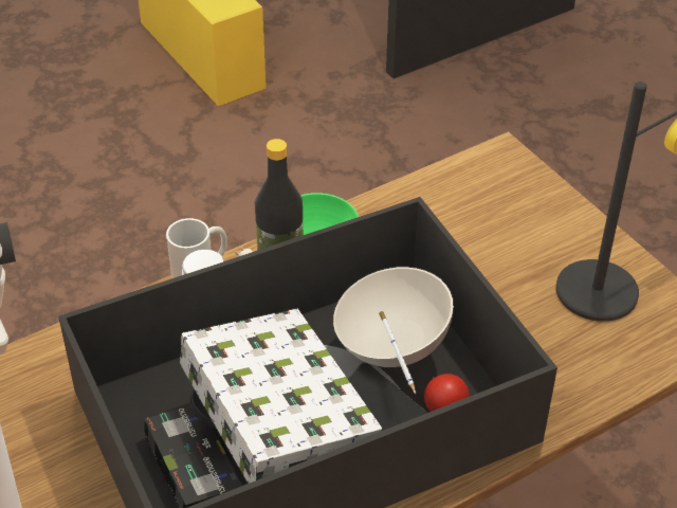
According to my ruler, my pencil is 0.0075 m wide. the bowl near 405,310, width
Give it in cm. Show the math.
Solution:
Depth ≈ 194.1 cm
Endpoints: (333, 317), (451, 317)
Apparent span = 451 − 333 = 118 px
Focal length ≈ 1270 px
True span = depth × apparent span / focal length = 194.1 × 118 / 1270 = 18.0 cm
